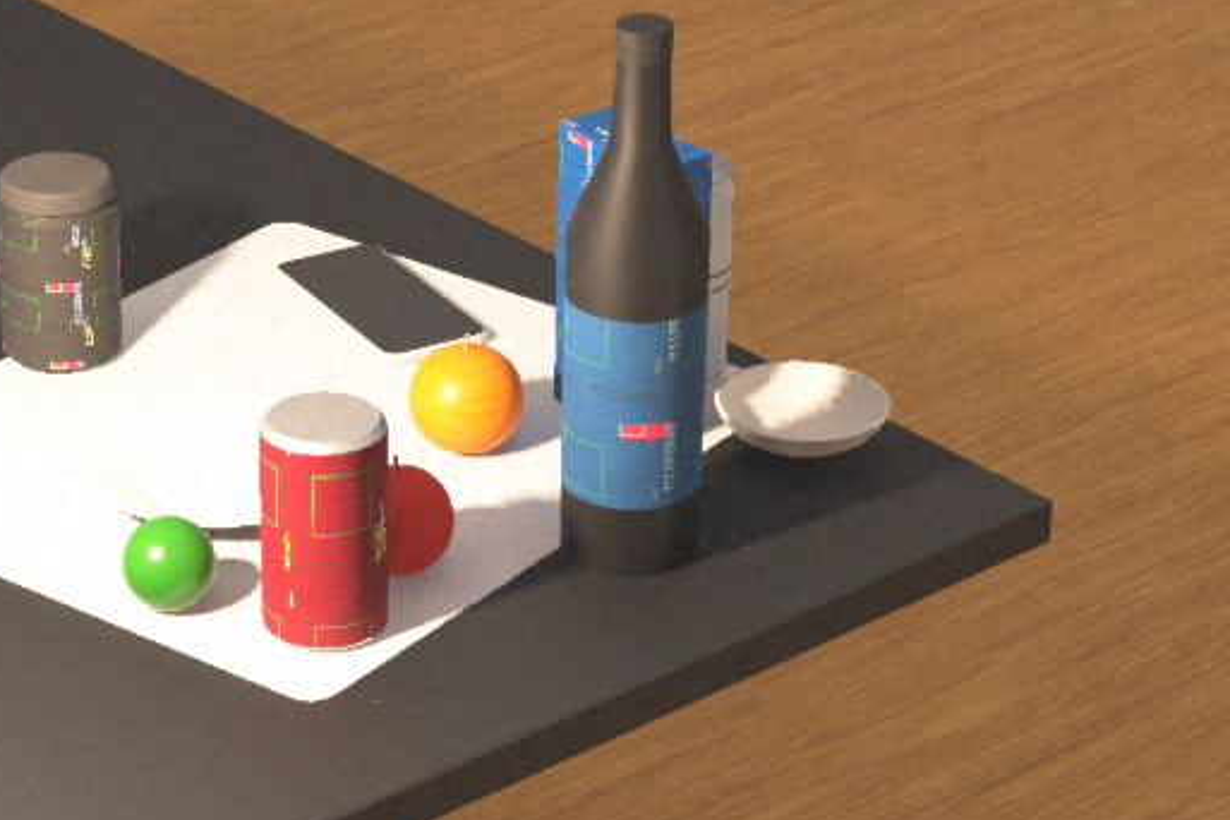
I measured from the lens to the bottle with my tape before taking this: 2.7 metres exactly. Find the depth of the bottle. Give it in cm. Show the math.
Distance ≈ 270.0 cm, as given
So the depth is 270.0 cm.
